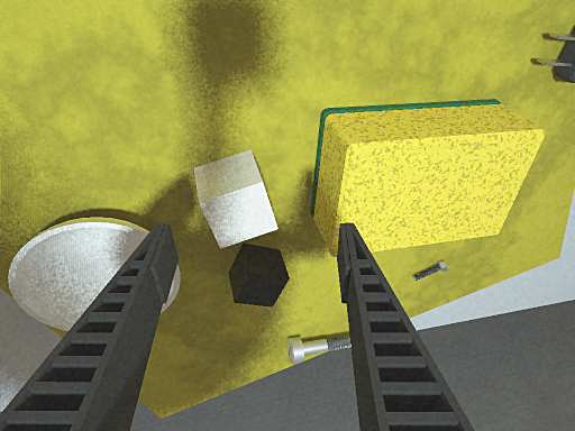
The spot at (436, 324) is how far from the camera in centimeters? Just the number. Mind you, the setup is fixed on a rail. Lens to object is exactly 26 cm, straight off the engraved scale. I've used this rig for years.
26
